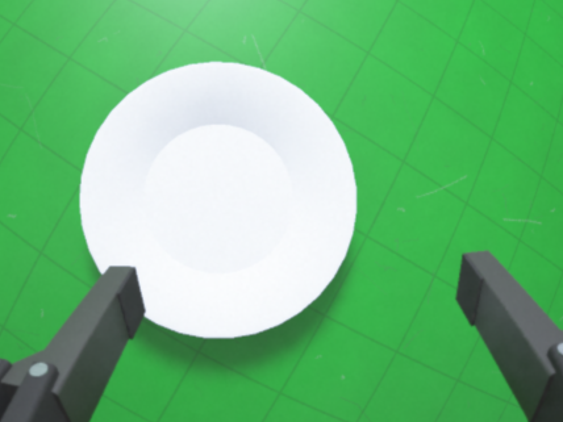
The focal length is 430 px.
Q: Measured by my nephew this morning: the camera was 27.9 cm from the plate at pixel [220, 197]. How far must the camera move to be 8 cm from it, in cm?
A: 19.9 cm
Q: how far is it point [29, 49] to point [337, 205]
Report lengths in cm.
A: around 25.2 cm
